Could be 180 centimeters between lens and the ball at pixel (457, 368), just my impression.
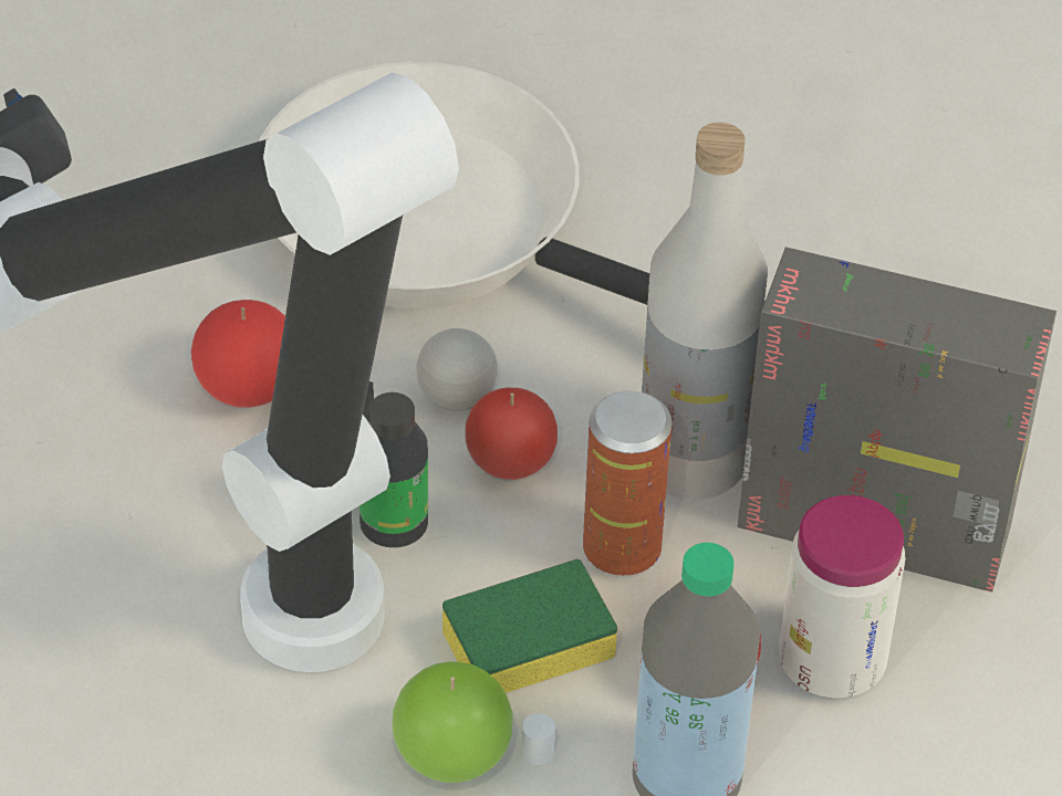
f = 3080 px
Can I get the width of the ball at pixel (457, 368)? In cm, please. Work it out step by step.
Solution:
Depth ≈ 212.5 cm
Opposite edges: (428, 396), (485, 339)
Size in pixels = √((485 − 428)² + (396 − 339)²) = 81 px
Physical size = depth × size in pixels / focal length = 212.5 × 81 / 3080 = 5.6 cm
